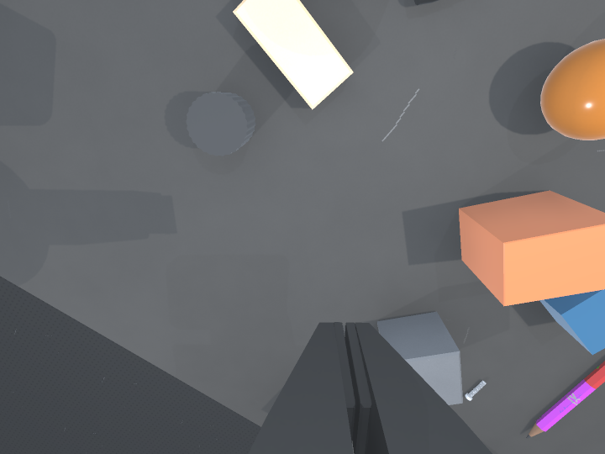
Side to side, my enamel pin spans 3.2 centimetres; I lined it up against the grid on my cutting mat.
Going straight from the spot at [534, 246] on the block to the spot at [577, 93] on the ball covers 6.6 centimetres.
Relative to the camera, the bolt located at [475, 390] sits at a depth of 24.3 centimetres.
